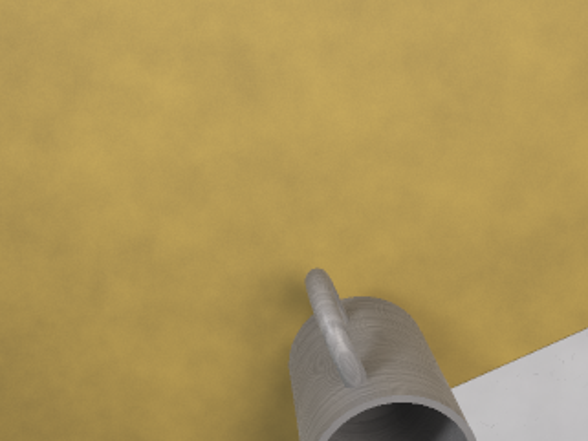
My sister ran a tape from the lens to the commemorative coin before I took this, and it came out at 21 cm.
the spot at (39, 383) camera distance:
40.3 cm
